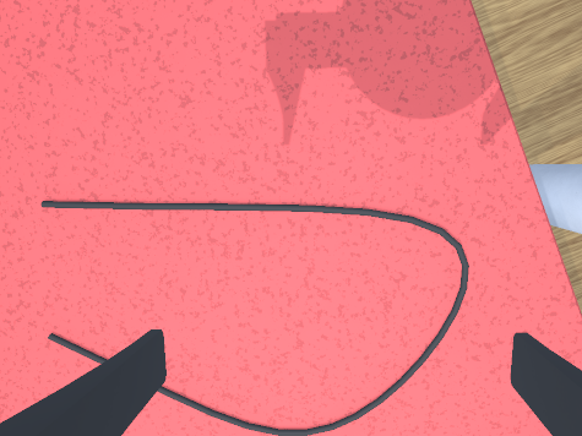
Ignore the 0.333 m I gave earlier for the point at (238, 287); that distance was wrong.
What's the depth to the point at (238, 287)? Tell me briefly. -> It's roughly 0.291 m from the lens.
